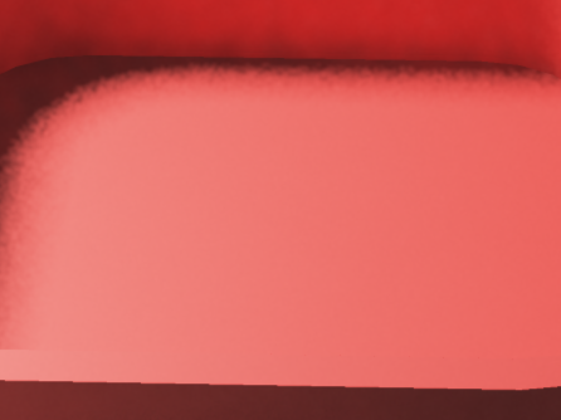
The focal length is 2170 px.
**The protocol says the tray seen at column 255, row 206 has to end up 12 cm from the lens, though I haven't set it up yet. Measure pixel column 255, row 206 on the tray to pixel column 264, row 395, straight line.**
That's roughly 11.1 cm.

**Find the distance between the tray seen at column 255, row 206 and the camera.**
Depth: 44.1 cm.

